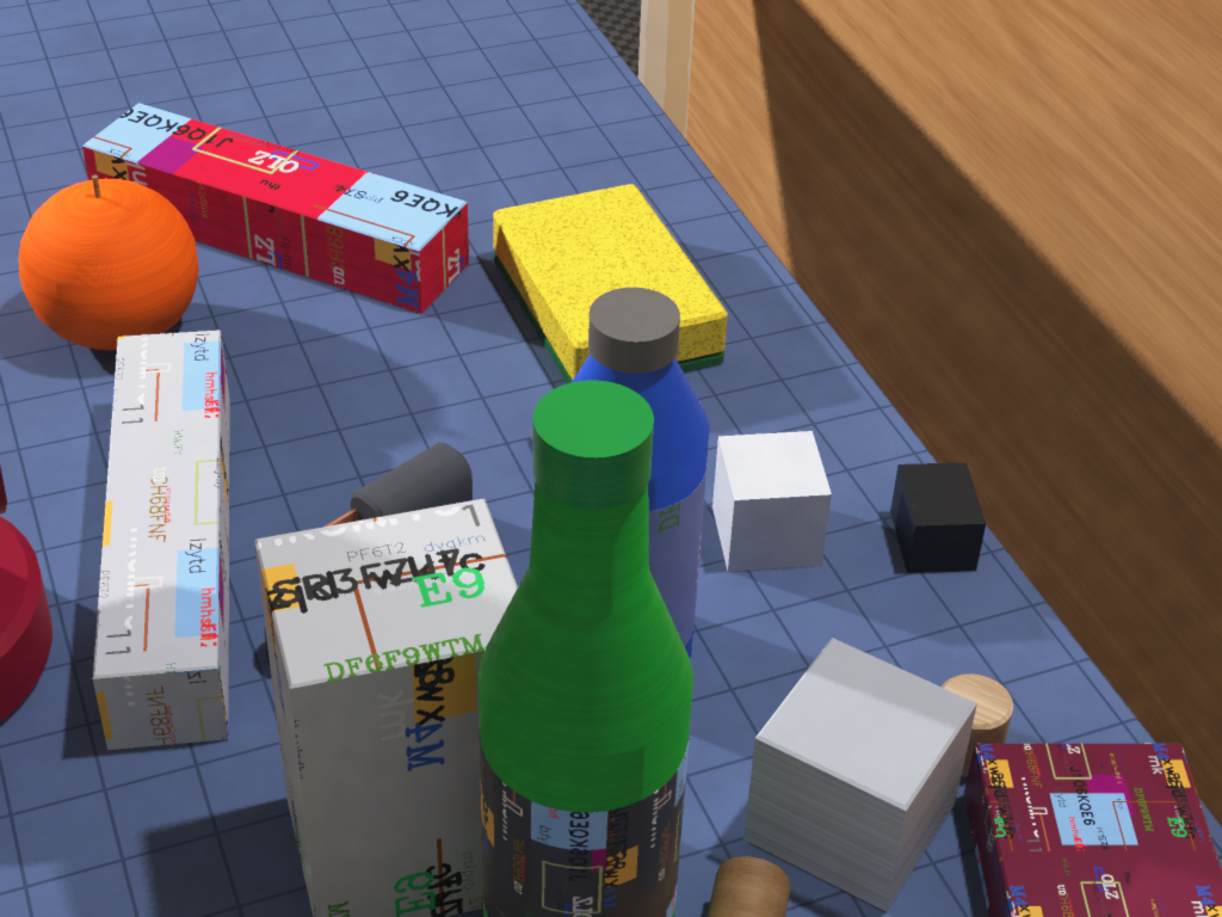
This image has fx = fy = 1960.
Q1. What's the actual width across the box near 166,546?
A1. 0.046 m.

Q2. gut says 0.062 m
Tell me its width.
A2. 0.046 m.

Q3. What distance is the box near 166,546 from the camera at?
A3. 0.724 m.

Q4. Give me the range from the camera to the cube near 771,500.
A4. 0.756 m.

